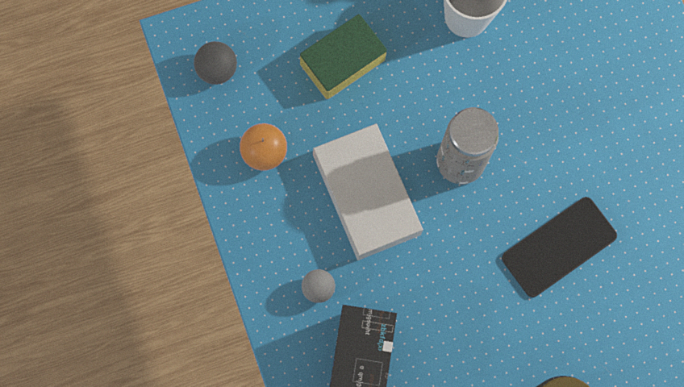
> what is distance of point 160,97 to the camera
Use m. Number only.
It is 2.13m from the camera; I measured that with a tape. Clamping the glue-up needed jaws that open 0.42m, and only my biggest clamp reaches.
2.13
